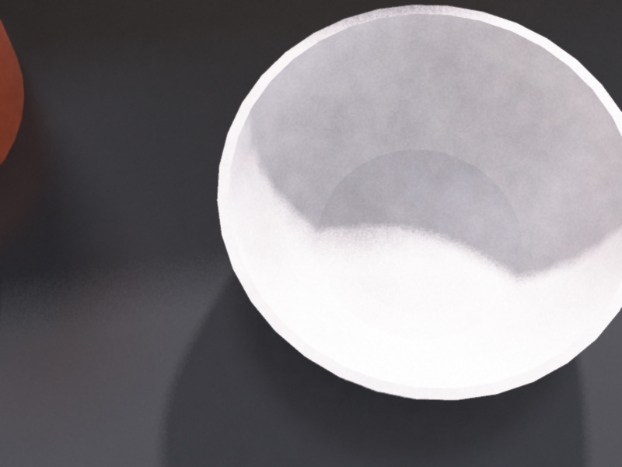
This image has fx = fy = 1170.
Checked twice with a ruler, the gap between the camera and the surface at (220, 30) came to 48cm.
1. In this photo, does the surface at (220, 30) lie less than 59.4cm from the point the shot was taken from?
Yes.
